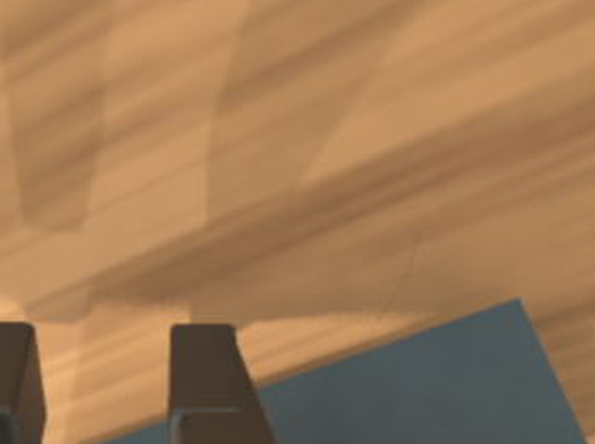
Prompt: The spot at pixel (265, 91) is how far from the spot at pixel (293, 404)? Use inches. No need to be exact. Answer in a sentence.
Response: I'd say 2 in.

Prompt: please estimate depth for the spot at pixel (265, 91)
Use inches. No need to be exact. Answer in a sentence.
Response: The camera is 4 in from the spot at pixel (265, 91).

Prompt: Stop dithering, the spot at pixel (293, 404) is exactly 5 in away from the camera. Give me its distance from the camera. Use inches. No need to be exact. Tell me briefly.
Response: From what you told me, 5 in.

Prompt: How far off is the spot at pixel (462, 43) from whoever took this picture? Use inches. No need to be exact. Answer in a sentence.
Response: The depth is 4 in.

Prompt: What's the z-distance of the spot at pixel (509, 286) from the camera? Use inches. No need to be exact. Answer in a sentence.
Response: The depth is 5 in.

